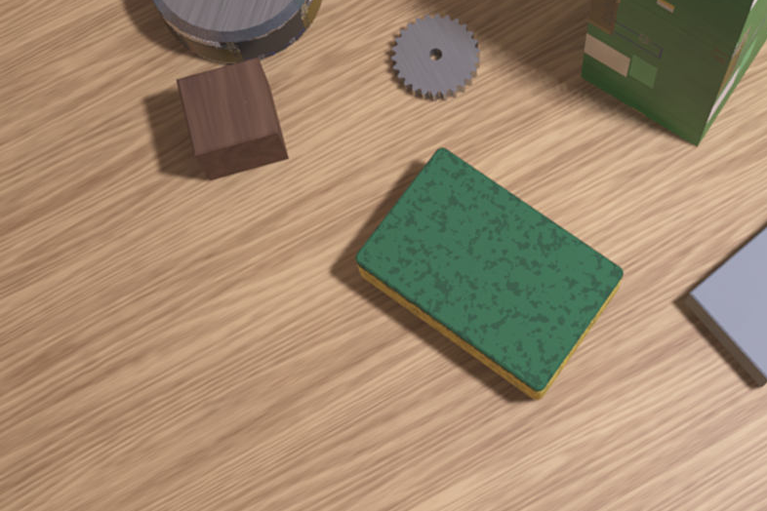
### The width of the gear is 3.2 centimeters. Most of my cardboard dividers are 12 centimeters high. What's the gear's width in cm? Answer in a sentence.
Width-wise, the gear comes in at 3.2 cm.

